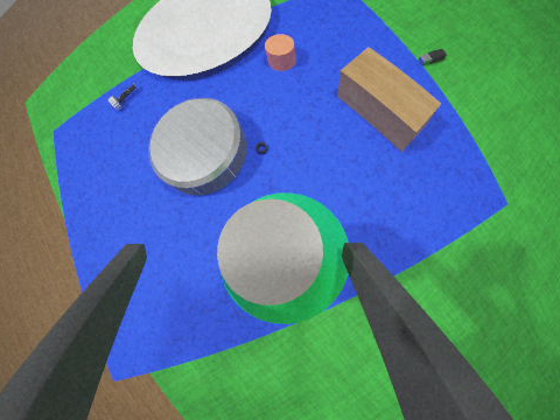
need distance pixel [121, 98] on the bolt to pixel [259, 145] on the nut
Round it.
~0.17 metres
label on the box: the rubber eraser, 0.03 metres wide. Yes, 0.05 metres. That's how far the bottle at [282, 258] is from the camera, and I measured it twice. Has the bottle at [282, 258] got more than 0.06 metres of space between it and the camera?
no
